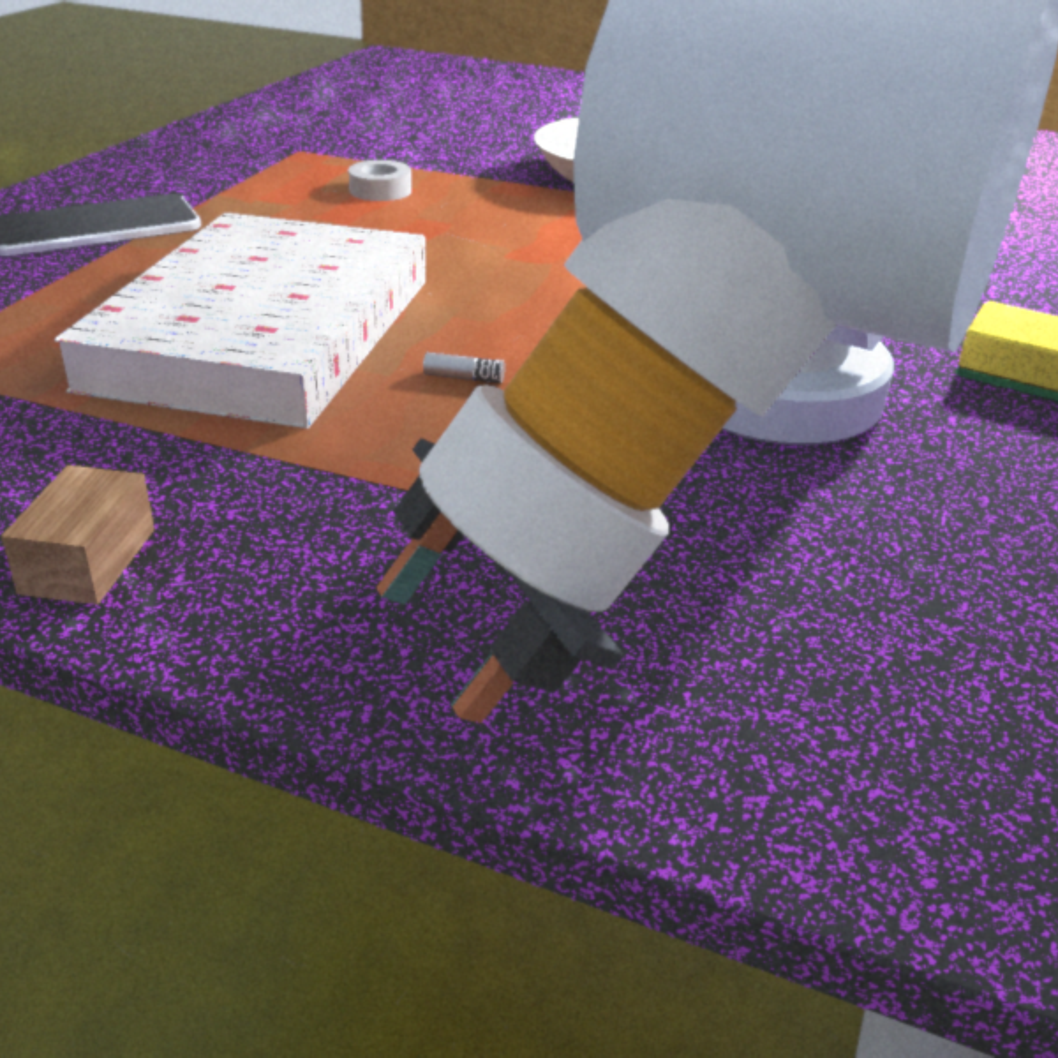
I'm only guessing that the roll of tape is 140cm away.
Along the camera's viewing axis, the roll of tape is 98cm out.
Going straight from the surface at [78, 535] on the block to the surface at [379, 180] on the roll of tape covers 56cm.
